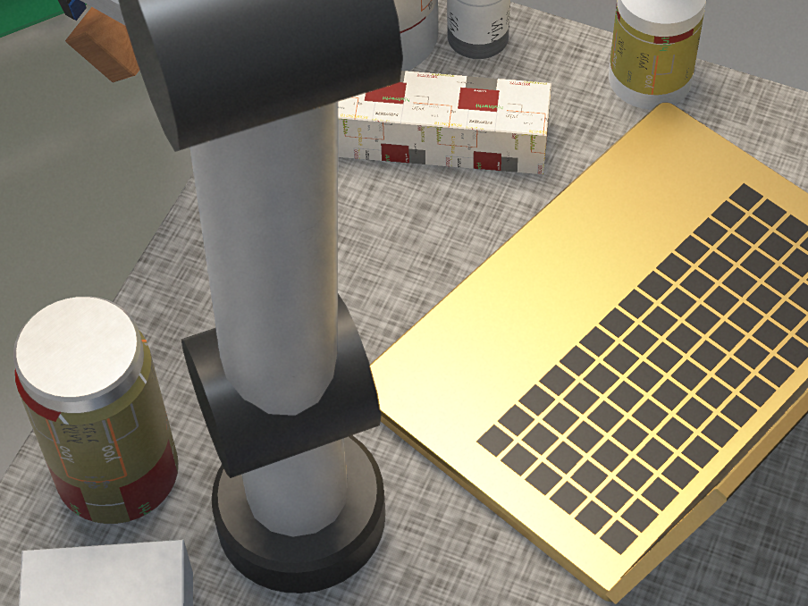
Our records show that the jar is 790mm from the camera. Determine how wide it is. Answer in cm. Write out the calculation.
Depth ≈ 79.0 cm (as stated)
Opposite edges: (34, 430), (159, 388)
Apparent size = √((159 − 34)² + (430 − 388)²) = 132 px
Focal length ≈ 1760 px
Real size = depth × apparent size / focal length = 79.0 × 132 / 1760 = 5.9 cm
